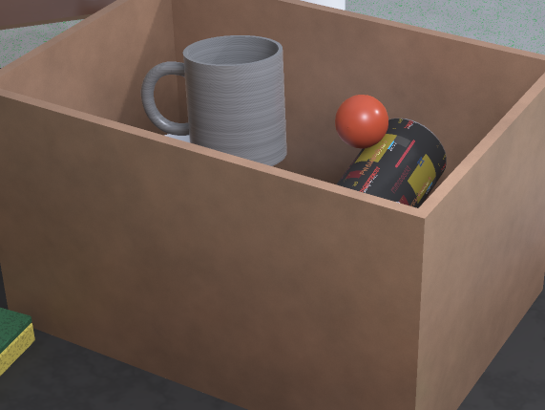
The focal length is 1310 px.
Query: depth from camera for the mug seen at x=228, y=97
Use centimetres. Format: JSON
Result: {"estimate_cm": 97.5}
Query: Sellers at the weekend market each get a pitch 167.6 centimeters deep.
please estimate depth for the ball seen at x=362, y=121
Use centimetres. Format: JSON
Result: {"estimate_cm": 102.4}
